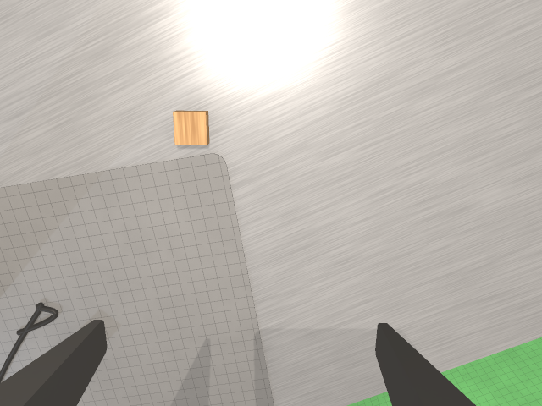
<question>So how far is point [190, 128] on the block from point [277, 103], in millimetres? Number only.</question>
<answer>83</answer>
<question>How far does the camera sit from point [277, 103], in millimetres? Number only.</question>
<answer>371</answer>
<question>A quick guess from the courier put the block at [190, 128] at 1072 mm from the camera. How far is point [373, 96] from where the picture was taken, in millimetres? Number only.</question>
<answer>368</answer>
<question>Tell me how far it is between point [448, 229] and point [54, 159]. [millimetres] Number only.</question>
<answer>400</answer>
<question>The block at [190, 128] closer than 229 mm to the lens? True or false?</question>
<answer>false</answer>
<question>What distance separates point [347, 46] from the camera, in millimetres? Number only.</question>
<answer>356</answer>
